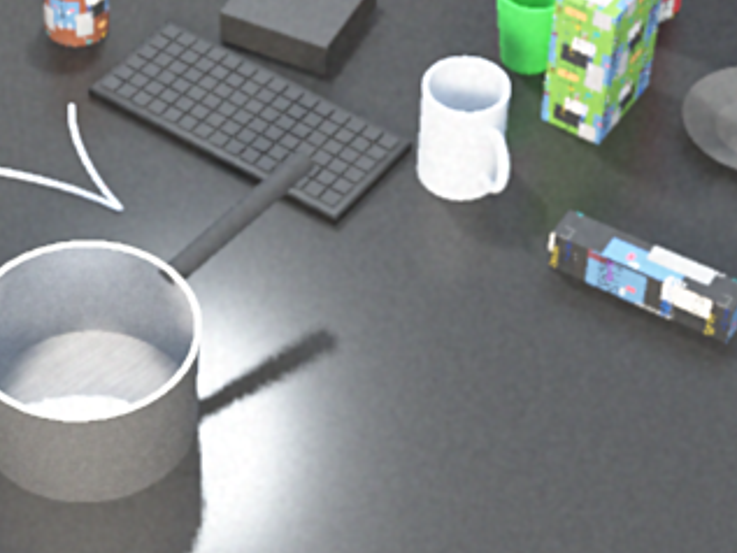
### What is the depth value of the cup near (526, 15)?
2.4 metres

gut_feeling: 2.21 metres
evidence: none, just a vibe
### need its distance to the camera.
2.4 metres

